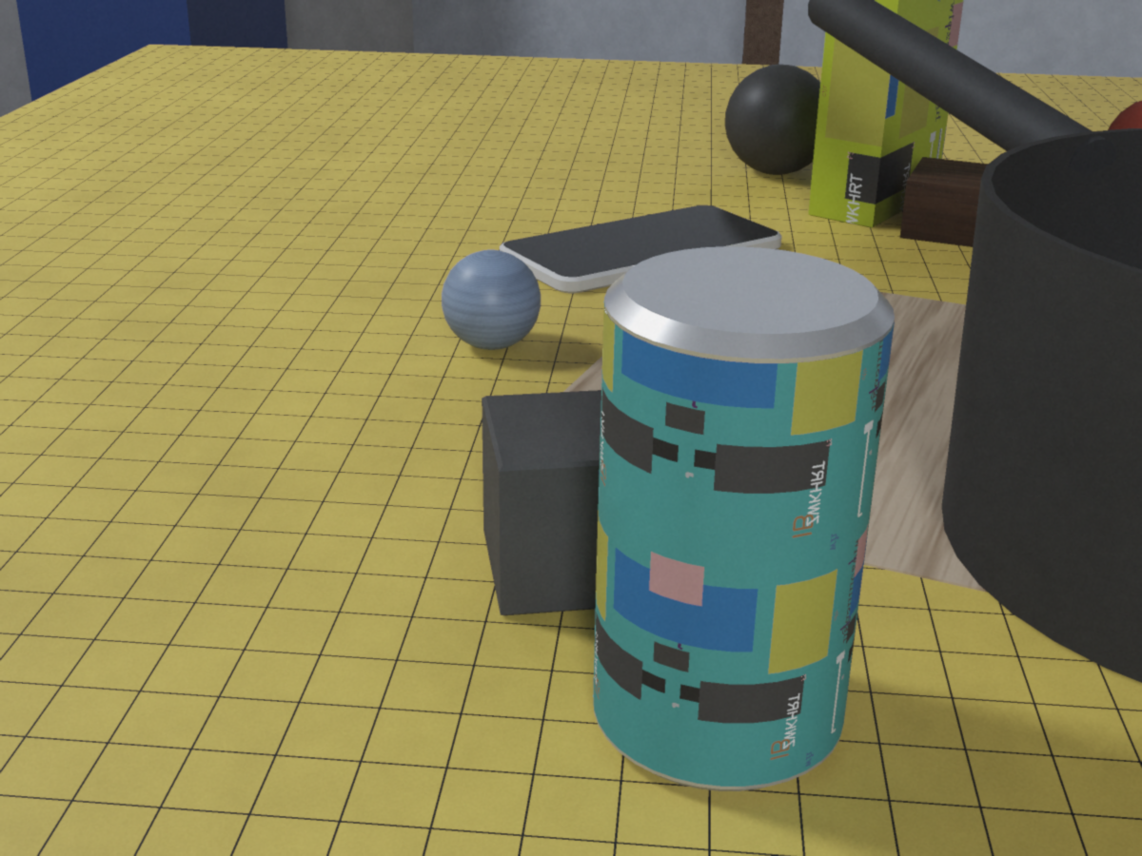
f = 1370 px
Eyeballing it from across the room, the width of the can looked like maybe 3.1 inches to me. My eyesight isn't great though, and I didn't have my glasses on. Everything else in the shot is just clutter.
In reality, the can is 2.5 inches wide.
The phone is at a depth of 27.7 inches.
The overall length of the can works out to 5.2 inches.
